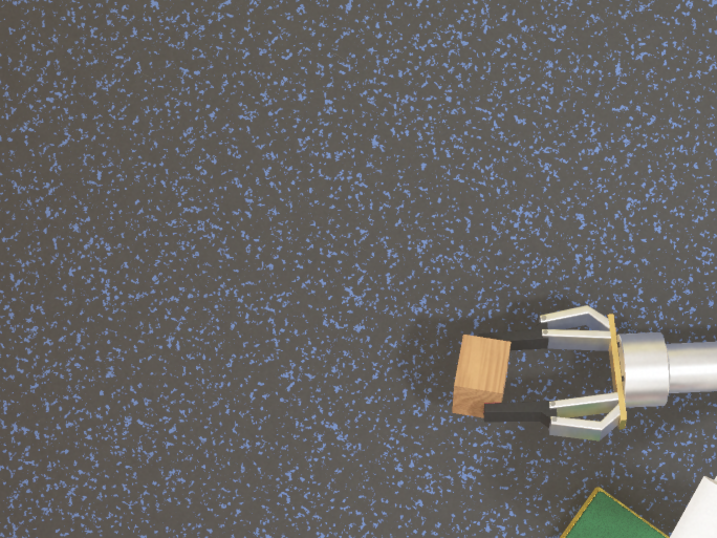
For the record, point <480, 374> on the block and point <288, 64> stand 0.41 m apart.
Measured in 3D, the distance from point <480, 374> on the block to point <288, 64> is 0.41 m.
